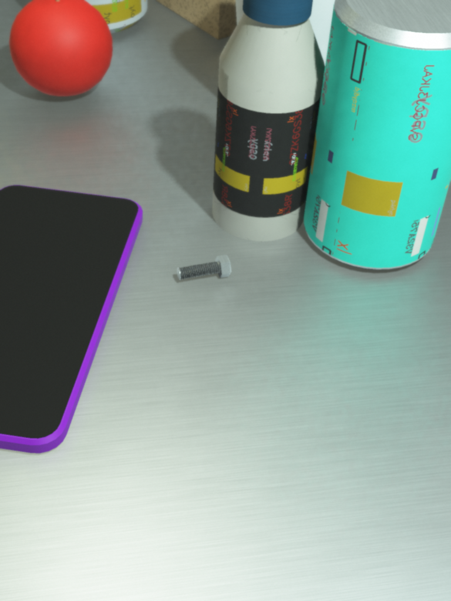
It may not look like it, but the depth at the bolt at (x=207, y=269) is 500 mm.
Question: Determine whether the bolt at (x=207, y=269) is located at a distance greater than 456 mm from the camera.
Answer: yes

